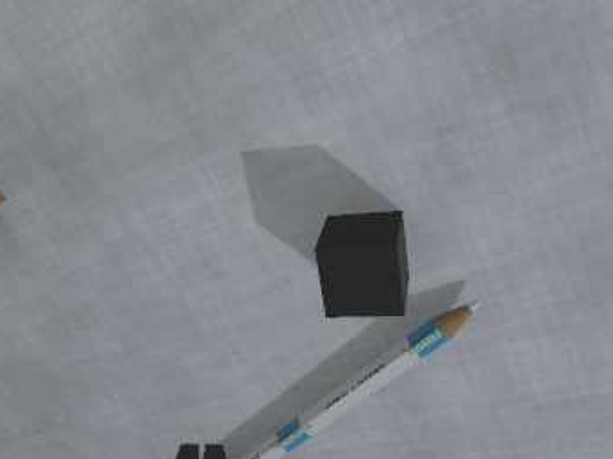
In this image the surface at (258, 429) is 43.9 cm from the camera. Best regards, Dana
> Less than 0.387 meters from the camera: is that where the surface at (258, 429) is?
no
